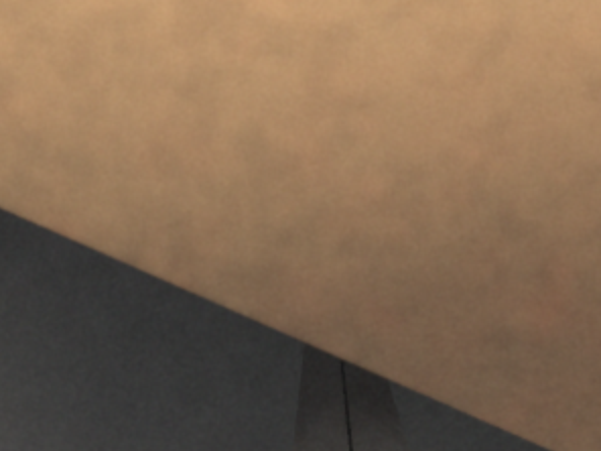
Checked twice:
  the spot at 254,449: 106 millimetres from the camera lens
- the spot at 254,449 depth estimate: 106 millimetres.
